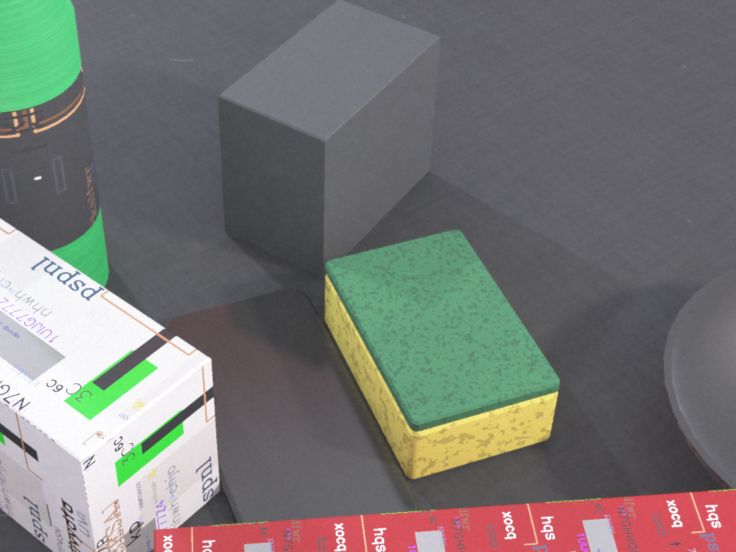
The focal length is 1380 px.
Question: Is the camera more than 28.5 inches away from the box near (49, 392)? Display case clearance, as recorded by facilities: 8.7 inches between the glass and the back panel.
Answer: Nope

